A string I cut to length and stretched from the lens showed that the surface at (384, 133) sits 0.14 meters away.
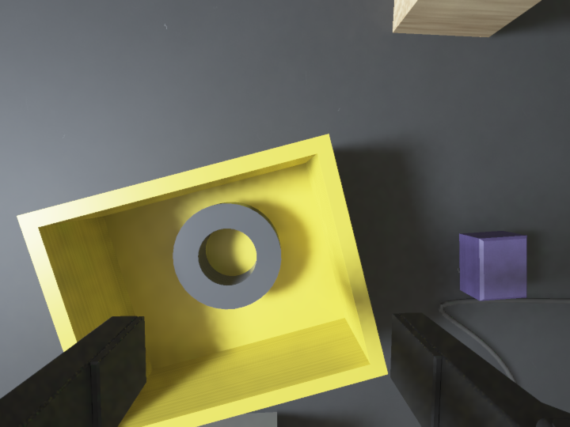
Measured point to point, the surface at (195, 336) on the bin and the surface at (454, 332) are 0.122 meters apart.
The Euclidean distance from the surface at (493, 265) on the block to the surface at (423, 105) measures 0.075 meters.
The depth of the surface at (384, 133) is 0.14 meters.
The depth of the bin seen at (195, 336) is 0.142 meters.
